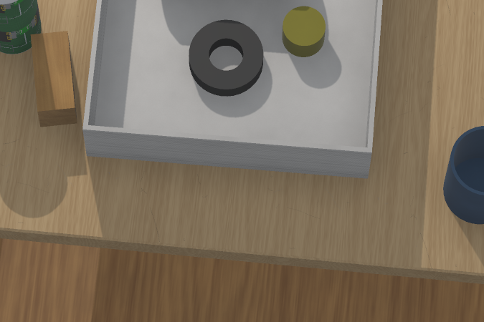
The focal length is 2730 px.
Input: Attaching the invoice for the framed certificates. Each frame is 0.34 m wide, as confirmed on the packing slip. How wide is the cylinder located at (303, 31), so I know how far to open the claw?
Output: 0.04 m
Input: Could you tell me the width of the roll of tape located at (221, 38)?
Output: 0.07 m
